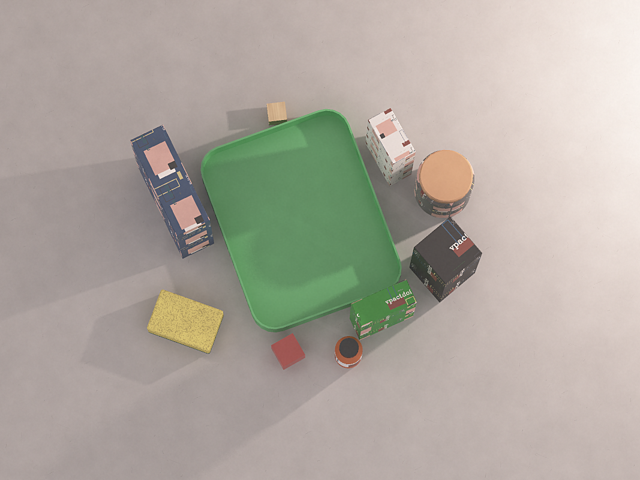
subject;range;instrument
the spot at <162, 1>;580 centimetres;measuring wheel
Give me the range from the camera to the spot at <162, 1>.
580 centimetres
